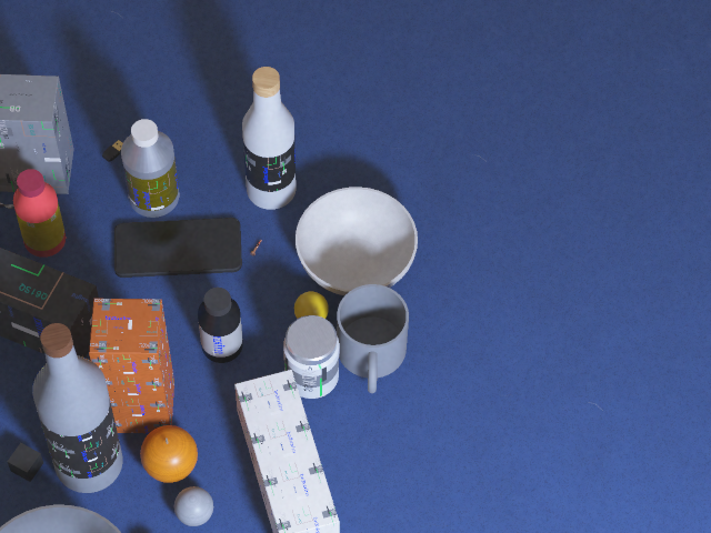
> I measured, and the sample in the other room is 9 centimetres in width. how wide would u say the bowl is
14 centimetres
